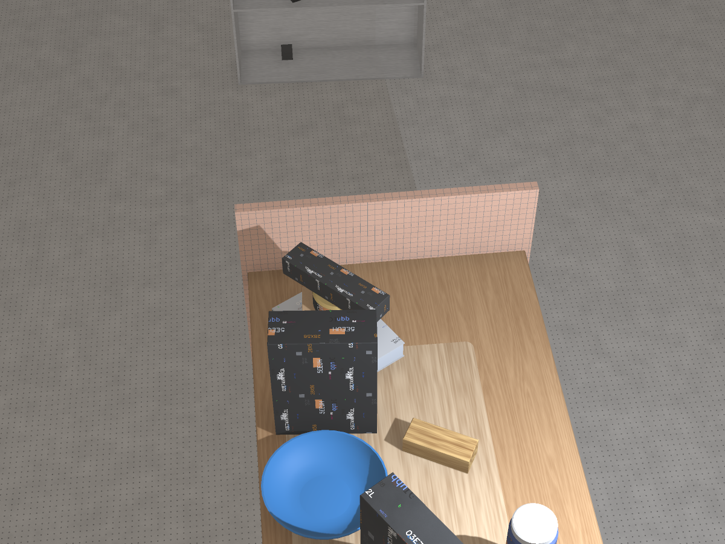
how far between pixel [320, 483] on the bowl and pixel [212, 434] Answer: 1.01 meters
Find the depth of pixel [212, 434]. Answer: 2.85 meters
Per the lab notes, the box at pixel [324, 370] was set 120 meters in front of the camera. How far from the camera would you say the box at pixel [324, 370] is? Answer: That 120 meters doesn't fit this picture. I'd estimate 1.83 meters.
